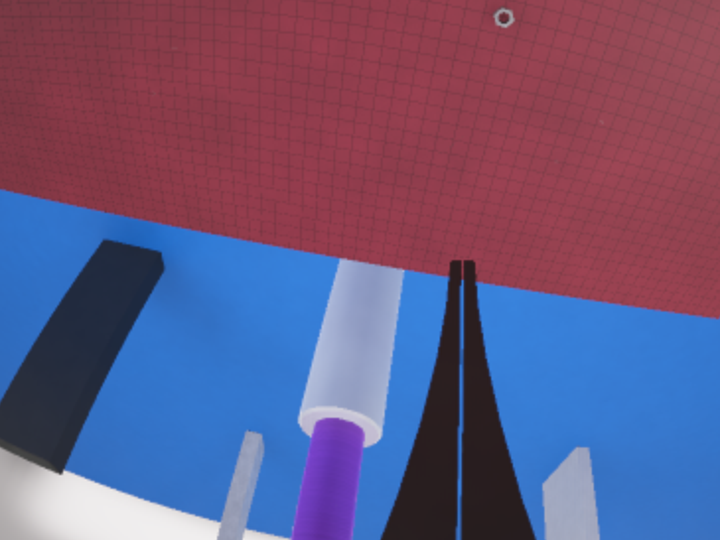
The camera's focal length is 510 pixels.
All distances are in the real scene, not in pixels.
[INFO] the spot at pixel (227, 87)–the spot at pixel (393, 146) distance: 11.1 cm.
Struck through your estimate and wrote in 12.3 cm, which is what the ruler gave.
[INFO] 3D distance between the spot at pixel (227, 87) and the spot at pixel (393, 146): 12.3 cm.
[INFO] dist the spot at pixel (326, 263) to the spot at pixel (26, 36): 149.1 cm.
